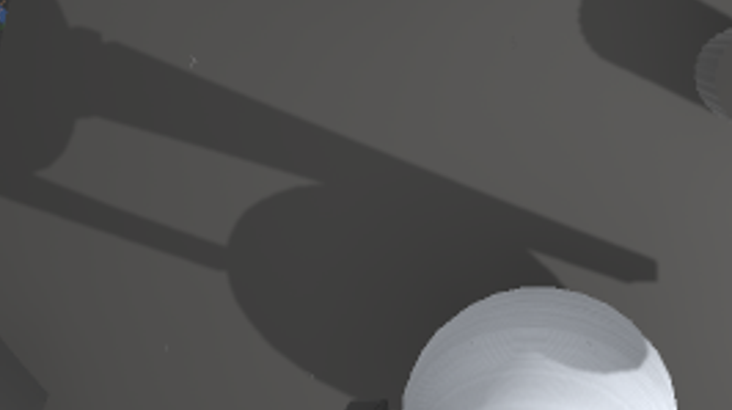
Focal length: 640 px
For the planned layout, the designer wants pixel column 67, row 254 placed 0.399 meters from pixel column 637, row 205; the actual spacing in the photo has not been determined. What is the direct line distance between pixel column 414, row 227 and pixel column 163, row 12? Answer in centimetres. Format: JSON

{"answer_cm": 8.5}

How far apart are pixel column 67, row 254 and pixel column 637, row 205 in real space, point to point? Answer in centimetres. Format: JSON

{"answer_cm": 16.5}

